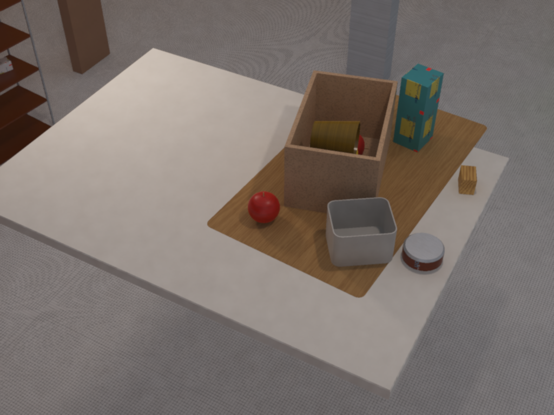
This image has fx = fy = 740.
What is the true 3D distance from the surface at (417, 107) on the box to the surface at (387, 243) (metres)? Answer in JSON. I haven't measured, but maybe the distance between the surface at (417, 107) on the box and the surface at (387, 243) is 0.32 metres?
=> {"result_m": 0.4}
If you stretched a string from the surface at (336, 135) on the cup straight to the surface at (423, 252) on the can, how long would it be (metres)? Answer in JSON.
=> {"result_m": 0.31}
